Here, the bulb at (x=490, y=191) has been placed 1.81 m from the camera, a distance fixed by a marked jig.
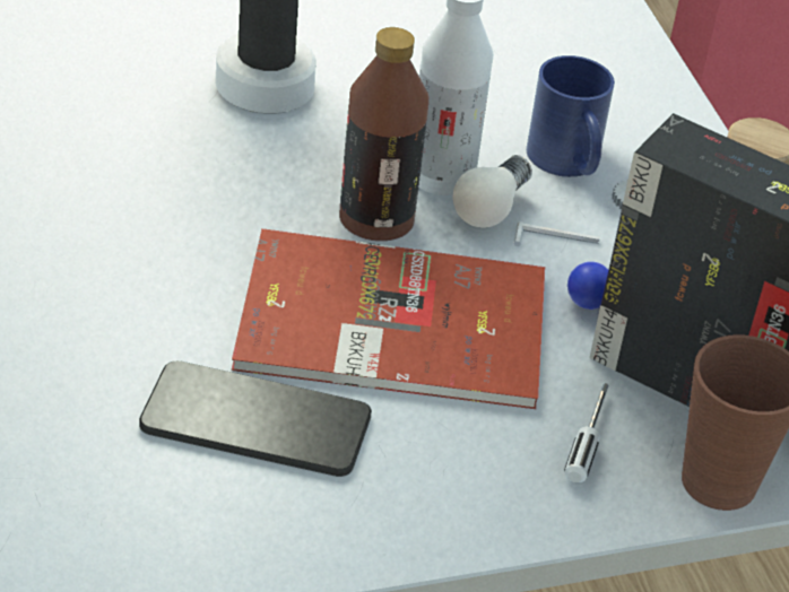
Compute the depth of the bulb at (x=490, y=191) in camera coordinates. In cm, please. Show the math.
Depth = 181.0 cm (from the question)
No estimate is needed, so the answer is 181.0 cm.
